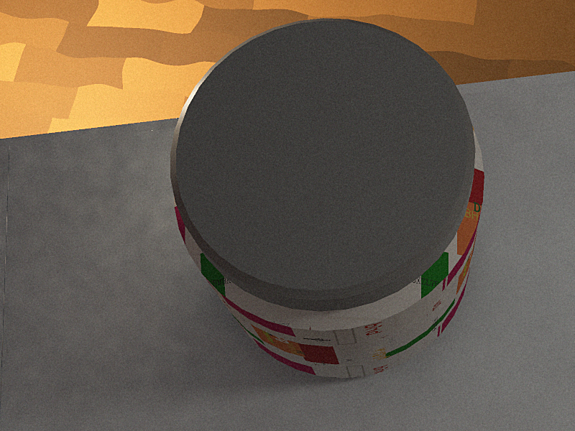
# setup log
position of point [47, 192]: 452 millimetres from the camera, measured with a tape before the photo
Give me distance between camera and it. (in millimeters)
From what you told me, 452 millimetres.

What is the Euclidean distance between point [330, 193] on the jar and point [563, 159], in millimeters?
Straight line: 164 millimetres.

